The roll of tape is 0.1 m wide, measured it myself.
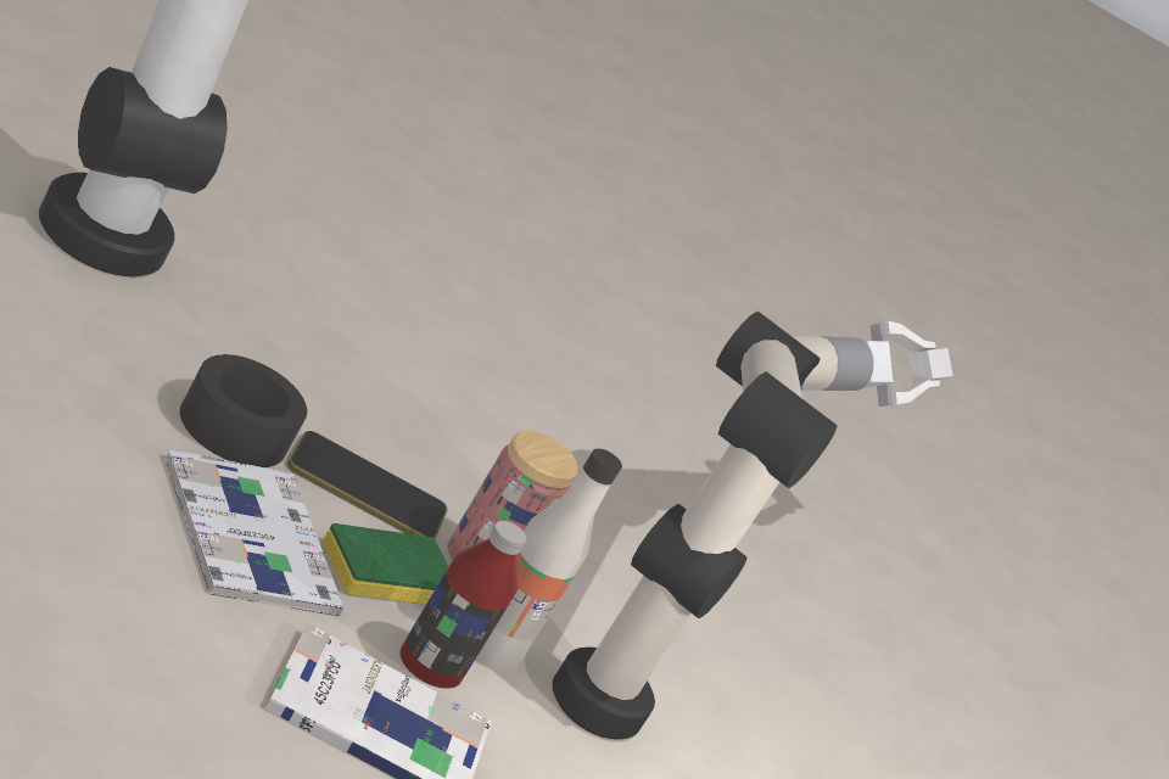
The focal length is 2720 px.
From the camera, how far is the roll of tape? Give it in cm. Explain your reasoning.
Physical size = 10.0 cm (as stated)
Endpoints: (191, 385), (295, 437)
Apparent size = sqrt((295 - 191)**2 + (437 - 385)**2) = 116 px
Depth = focal length * physical size / apparent size = 2720 * 10.0 / 116 = 234.5 cm
